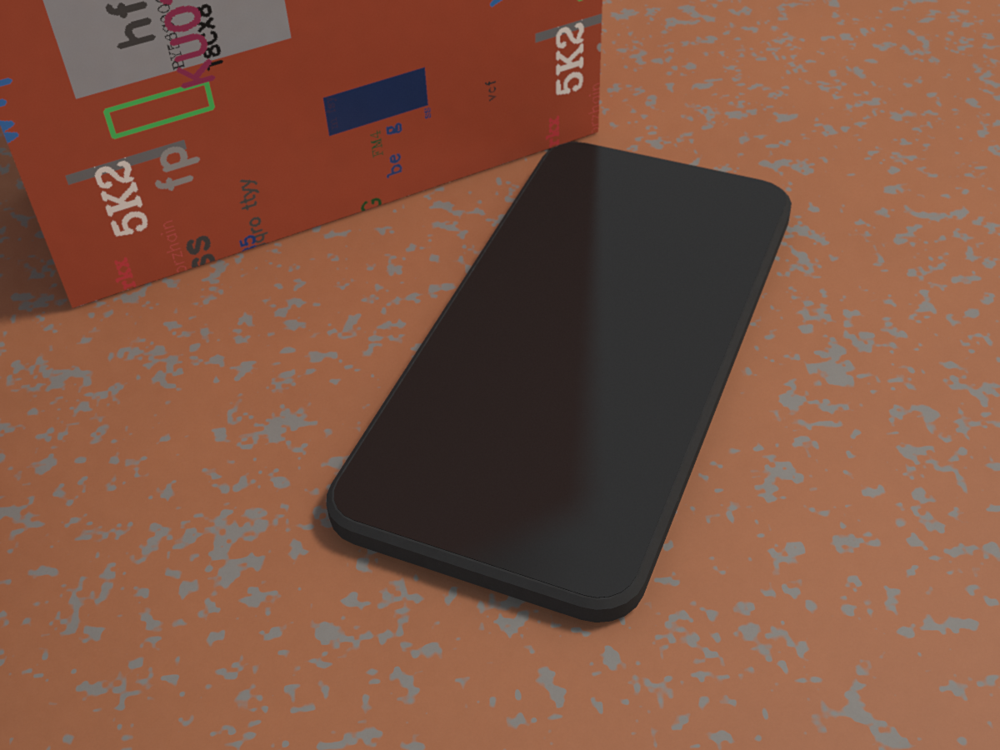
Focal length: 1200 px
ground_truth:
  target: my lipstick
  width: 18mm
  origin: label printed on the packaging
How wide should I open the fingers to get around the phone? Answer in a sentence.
The phone measures 77mm across.
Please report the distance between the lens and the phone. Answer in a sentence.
Measured from the camera, the phone is 301mm away.
